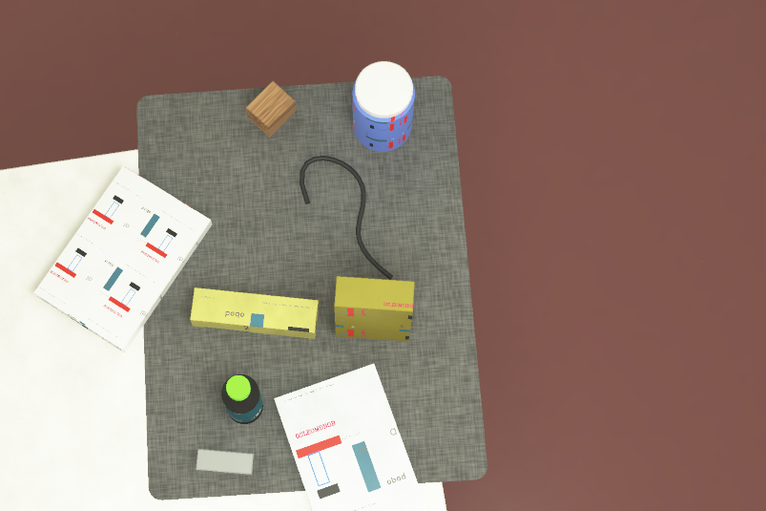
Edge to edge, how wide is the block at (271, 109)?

0.06 meters

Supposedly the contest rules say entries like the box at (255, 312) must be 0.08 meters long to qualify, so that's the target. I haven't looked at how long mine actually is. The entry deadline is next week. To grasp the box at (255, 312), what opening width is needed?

0.05 meters

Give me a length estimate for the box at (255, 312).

0.17 meters

